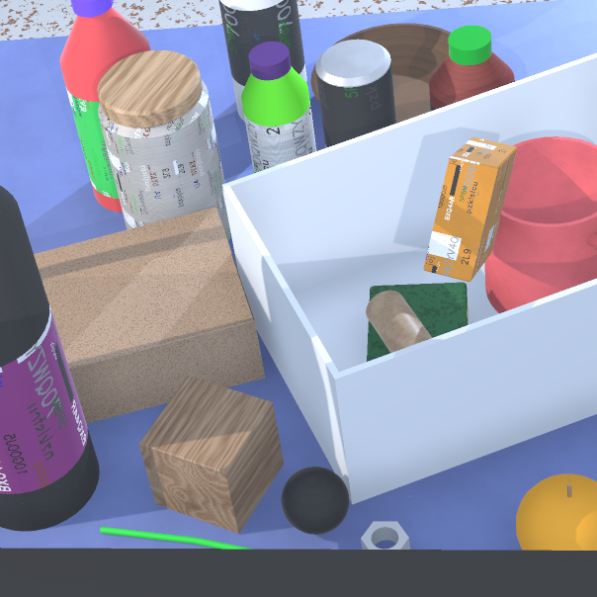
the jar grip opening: 7.8 centimetres
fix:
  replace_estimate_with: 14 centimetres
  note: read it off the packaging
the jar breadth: 14 centimetres
